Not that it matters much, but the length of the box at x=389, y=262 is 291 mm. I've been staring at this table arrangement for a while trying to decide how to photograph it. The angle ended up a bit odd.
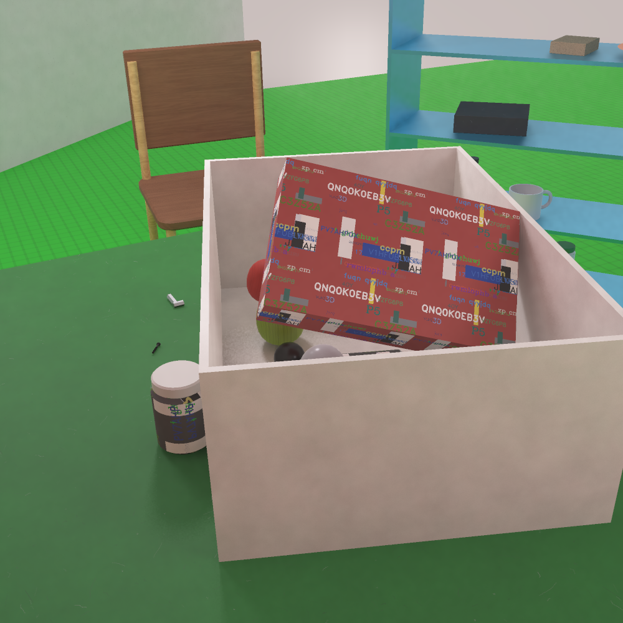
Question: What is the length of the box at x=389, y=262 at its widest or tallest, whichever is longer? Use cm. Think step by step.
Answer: Actual span ≈ 29.1 cm (as stated)
There's nothing to calculate: the length is 29.1 cm.
